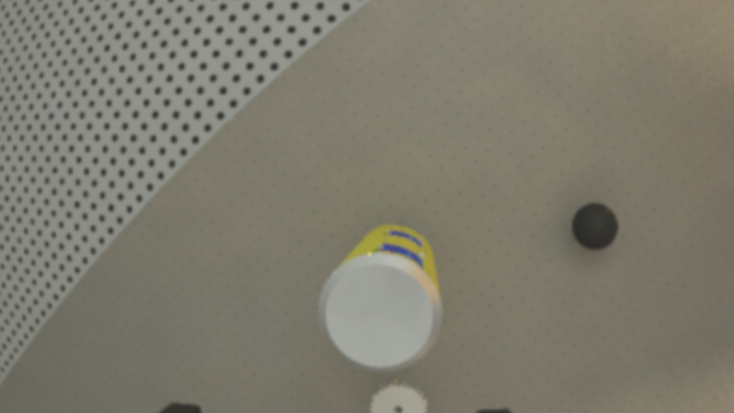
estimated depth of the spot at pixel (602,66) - 0.307m.
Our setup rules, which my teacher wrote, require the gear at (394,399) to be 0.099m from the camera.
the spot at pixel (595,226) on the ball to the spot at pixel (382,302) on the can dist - 0.165m.
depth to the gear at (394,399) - 0.328m.
